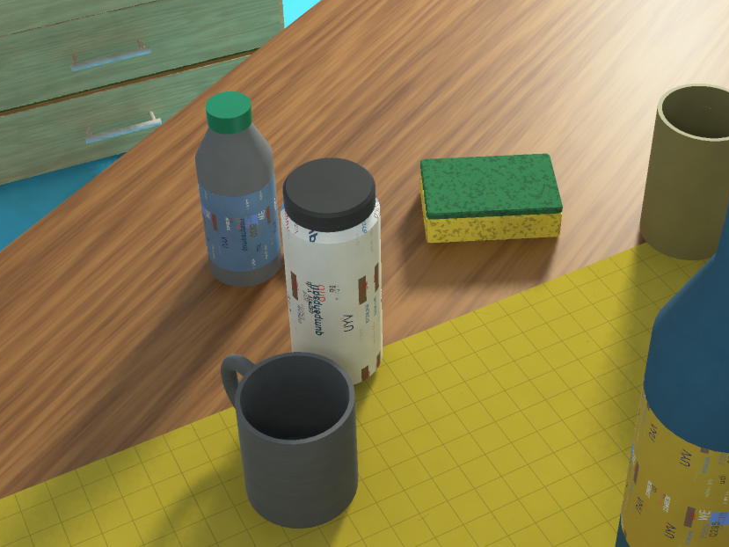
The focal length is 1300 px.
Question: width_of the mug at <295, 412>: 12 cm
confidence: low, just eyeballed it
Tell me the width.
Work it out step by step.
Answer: Depth ≈ 73.7 cm
Edge pixels: (239, 442), (356, 437)
Size in the image = √((356 - 239)² + (442 - 437)²) = 117 px
Real size = depth · size in the image / focal length = 73.7 · 117 / 1300 = 6.6 cm
